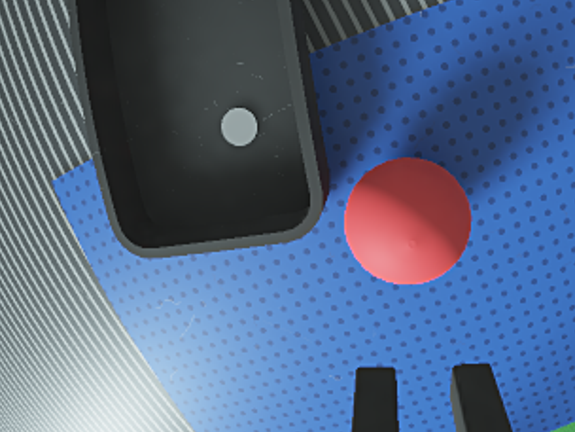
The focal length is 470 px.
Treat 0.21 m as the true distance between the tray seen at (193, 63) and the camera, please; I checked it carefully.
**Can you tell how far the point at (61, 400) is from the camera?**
0.31 m

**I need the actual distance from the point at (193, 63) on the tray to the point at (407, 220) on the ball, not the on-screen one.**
0.12 m

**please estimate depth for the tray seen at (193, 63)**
0.21 m

